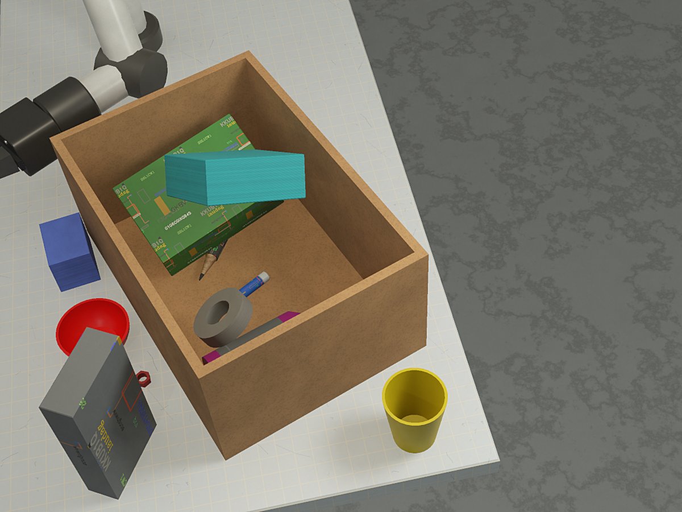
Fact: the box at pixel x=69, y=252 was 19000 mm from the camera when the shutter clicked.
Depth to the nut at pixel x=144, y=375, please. About 1115 mm.
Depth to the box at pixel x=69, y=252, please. About 1166 mm, going by the photo. Is 19000 mm a typo?
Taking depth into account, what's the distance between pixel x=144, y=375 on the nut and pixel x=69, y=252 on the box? Around 178 mm.
